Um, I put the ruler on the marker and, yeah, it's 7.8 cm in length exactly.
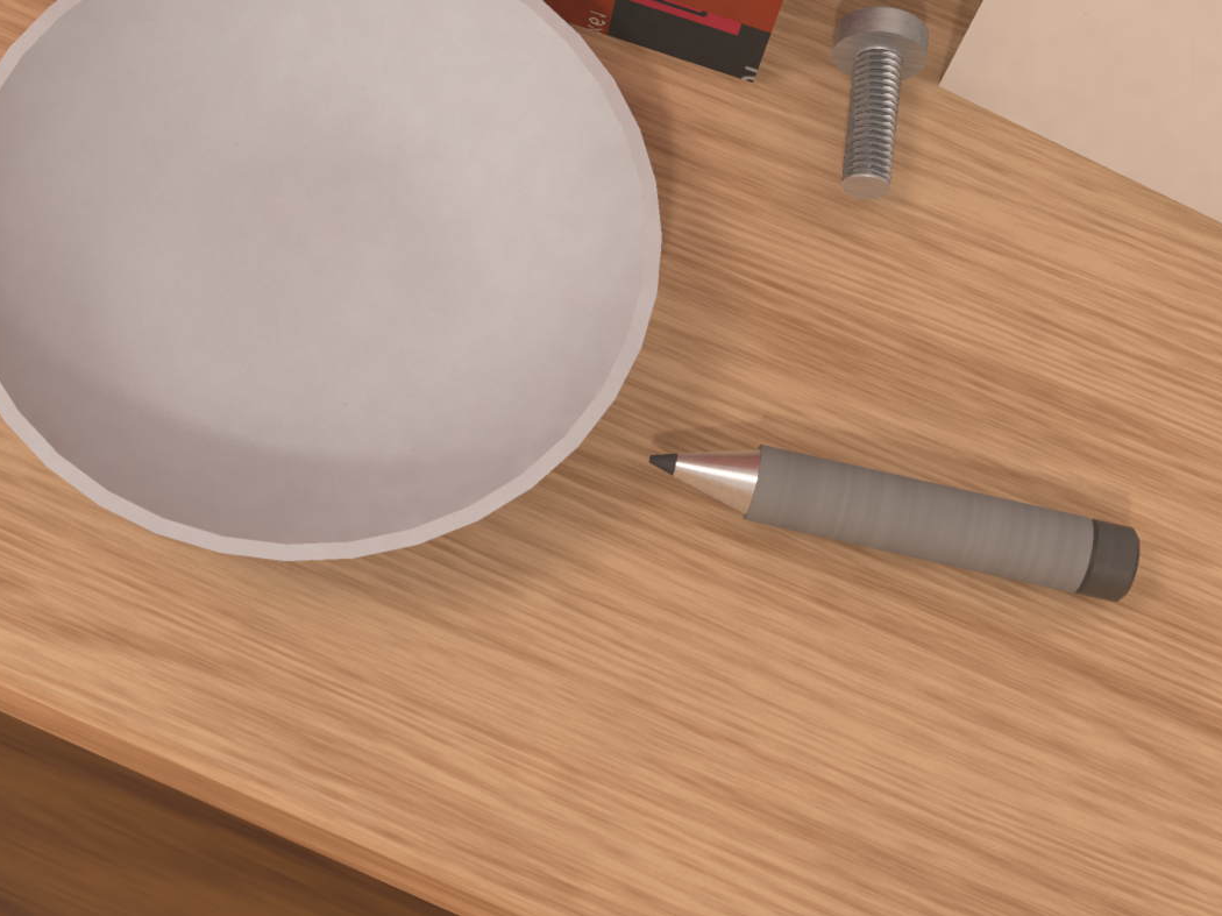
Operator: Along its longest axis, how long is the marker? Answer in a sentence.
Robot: It's 7.8 cm long.
